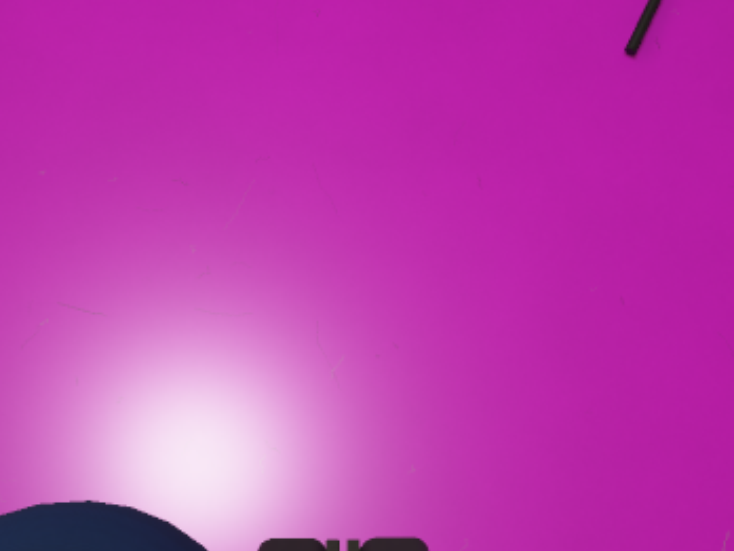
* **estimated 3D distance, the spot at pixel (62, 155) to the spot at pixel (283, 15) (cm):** 7
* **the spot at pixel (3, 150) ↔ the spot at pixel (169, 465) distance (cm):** 9
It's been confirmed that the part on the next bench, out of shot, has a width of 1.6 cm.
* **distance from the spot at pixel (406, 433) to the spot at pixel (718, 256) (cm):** 9
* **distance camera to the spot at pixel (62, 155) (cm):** 26
